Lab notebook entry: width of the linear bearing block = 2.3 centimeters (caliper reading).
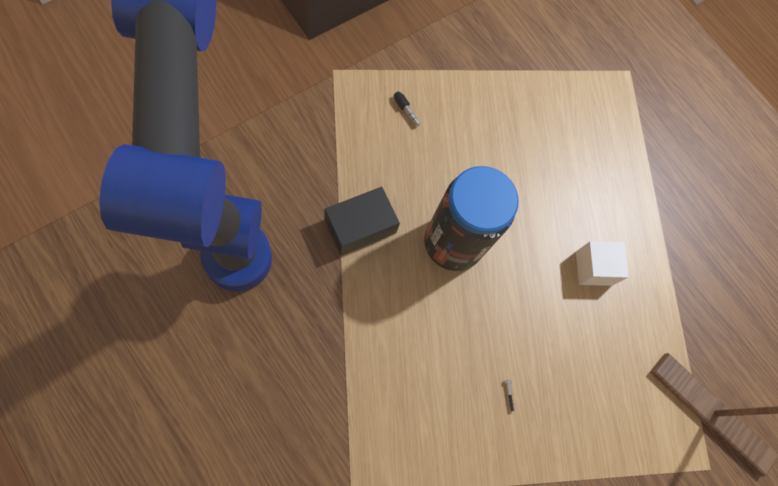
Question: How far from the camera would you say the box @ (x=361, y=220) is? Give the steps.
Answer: True span ≈ 7.5 cm
Endpoints: (330, 233), (392, 207)
Apparent span = sqrt((392 - 330)^2 + (233 - 207)^2) = 67 px
Focal length ≈ 620 px
Depth = focal length * true span / apparent span = 620 * 7.5 / 67 = 69.4 cm
